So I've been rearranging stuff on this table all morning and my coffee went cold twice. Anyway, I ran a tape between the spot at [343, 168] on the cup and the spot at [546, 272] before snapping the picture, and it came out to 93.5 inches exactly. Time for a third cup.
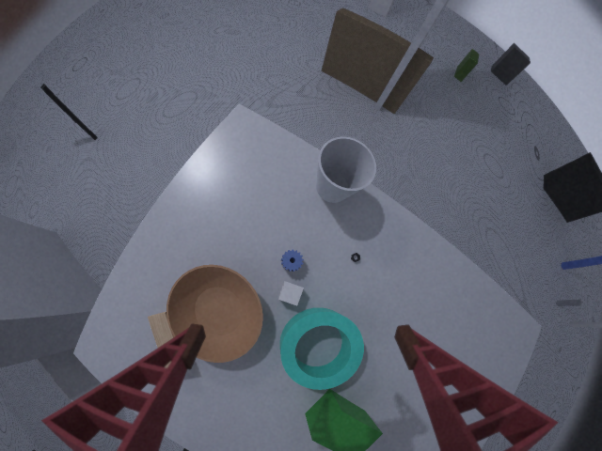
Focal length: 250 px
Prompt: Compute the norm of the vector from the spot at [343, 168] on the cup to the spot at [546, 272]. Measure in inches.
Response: 93.5

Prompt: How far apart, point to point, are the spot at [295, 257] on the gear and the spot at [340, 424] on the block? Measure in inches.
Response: 8.8

